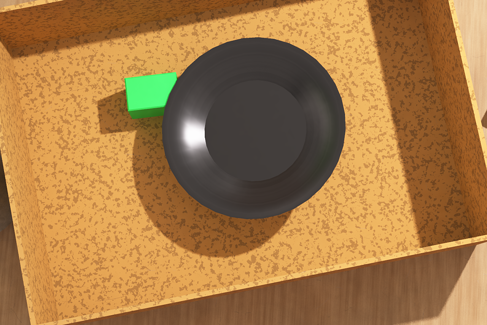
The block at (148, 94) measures 4 centimetres across.
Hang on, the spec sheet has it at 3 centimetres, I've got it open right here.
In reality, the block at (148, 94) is 3 centimetres wide.
